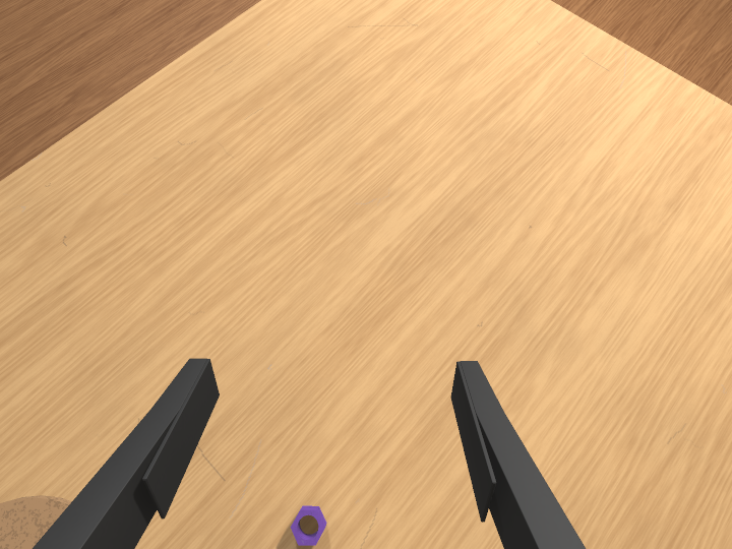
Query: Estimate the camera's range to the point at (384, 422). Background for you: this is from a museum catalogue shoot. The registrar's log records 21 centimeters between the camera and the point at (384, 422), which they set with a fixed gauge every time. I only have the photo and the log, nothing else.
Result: That's 21 centimeters.
